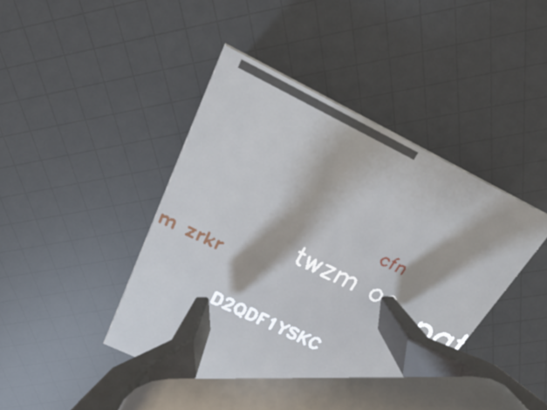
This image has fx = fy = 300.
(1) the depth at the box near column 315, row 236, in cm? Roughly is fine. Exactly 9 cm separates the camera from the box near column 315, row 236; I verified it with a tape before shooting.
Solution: 9 cm
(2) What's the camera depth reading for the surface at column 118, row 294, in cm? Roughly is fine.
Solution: around 12 cm
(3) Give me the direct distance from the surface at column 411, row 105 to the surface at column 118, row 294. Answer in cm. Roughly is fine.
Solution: around 13 cm
